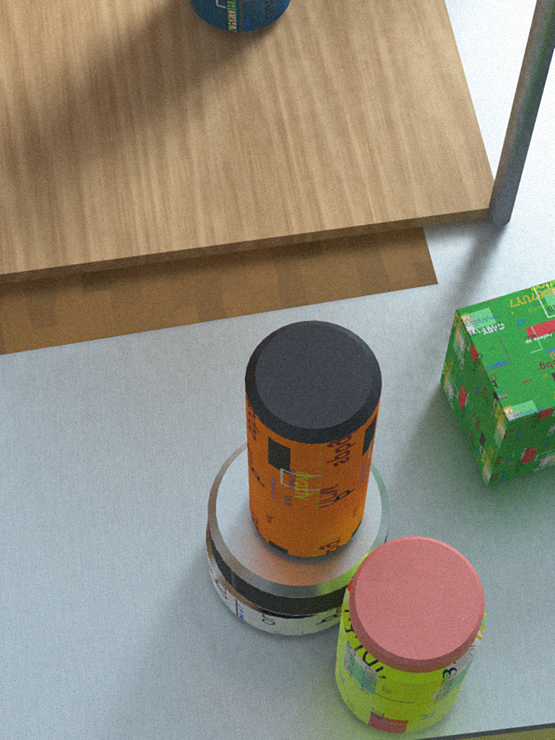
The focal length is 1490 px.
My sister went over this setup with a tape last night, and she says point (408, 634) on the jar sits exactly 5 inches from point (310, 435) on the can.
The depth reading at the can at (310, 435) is 26 inches.
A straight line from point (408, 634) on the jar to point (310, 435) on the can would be 5 inches long.
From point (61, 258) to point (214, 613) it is 10 inches.
